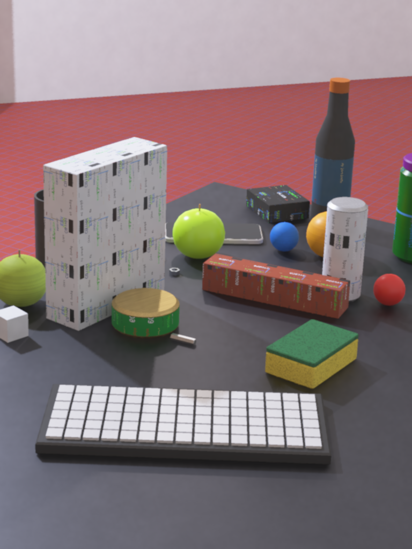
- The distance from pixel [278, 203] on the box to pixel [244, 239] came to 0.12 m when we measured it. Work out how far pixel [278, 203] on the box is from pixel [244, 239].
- 0.12 m
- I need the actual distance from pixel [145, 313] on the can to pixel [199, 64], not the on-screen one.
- 4.18 m
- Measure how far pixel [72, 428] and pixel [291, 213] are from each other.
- 0.75 m
